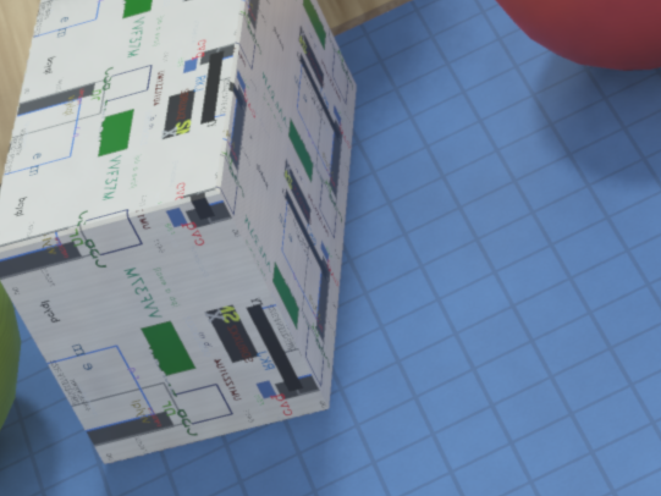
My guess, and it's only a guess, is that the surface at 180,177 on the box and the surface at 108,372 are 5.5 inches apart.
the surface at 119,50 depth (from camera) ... 33.1 inches.
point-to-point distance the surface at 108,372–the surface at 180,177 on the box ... 2.2 inches.
